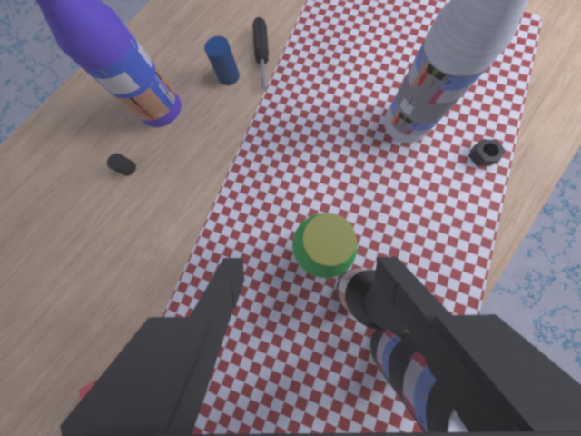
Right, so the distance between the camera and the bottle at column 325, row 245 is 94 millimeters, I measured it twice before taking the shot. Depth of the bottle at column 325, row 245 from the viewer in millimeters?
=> 94
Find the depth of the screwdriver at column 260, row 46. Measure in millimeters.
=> 213
